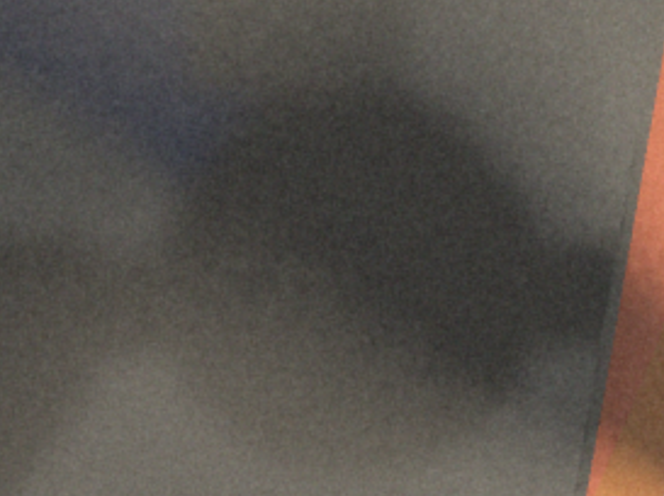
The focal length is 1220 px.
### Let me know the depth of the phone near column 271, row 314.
The camera sees the phone near column 271, row 314 at a depth of 5.4 inches.

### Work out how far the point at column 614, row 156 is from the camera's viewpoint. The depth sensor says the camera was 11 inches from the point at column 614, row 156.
The point at column 614, row 156 sits 11 inches from the camera.

